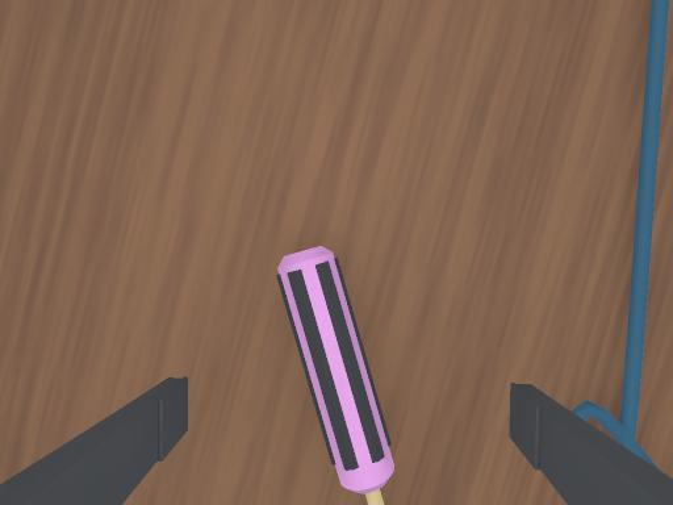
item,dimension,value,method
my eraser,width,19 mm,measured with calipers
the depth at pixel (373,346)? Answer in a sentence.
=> I'd estimate 156 mm.
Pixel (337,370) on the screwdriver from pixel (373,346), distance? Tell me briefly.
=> 22 mm
